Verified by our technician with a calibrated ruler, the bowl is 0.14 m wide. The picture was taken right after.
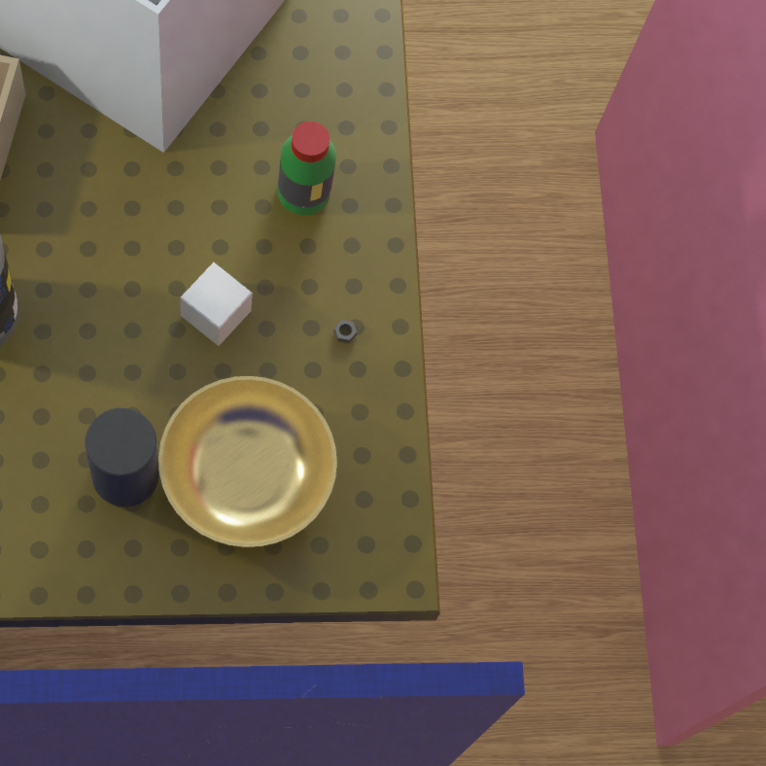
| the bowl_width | 0.14 m |
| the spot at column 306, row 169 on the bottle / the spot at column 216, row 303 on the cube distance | 0.13 m |
